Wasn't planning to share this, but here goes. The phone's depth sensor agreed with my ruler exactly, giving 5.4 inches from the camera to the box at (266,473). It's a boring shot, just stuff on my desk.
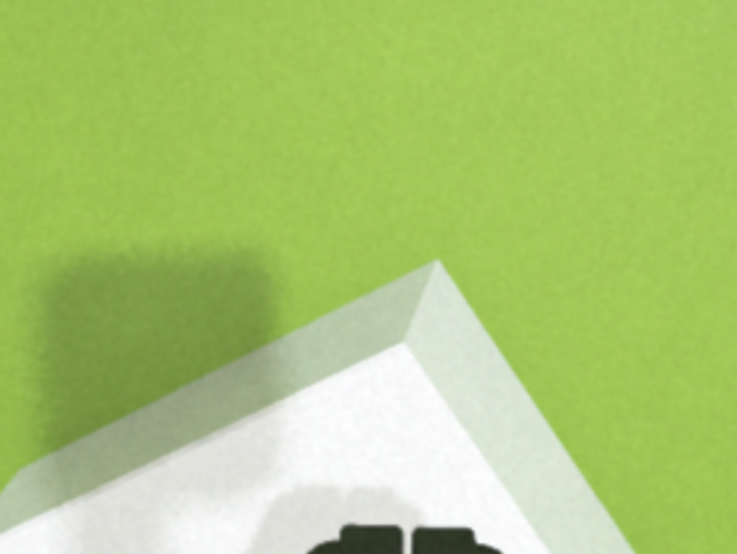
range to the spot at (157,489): 5.6 inches
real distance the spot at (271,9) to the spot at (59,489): 2.6 inches
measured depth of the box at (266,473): 5.4 inches
